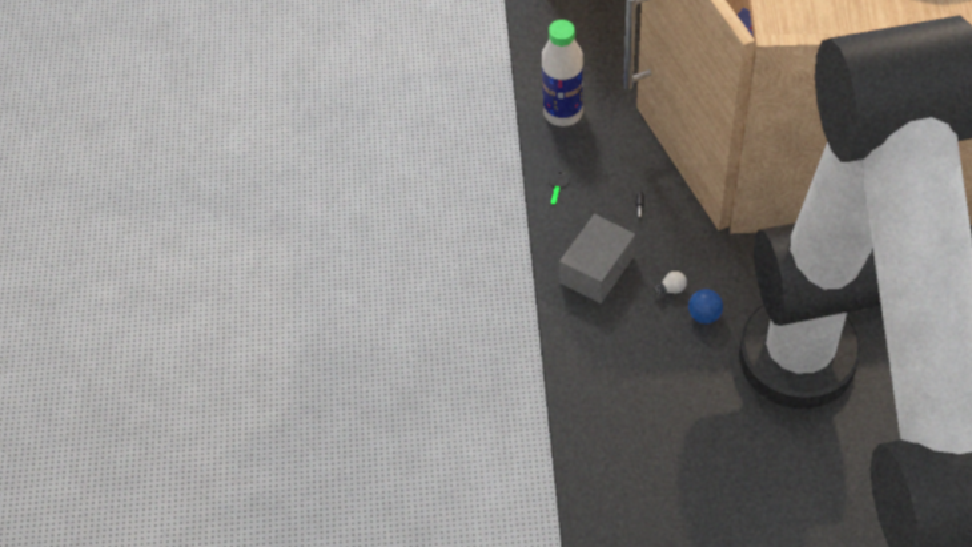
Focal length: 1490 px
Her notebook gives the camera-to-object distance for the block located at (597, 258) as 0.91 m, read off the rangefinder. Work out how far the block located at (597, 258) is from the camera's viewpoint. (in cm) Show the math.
Distance = 91.0 cm (your figure)
There's nothing to calculate: the depth is 91.0 cm.
